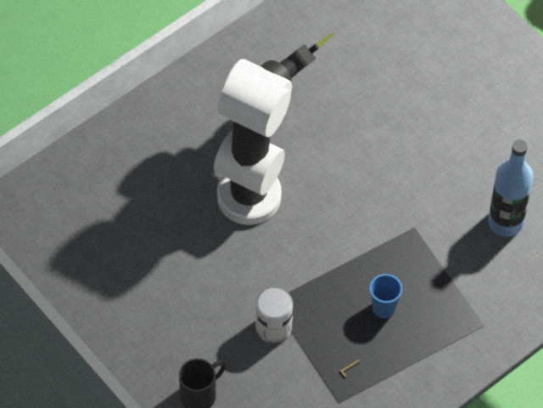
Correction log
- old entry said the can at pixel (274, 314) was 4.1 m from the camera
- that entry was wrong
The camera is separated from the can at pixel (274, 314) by 4.9 m.
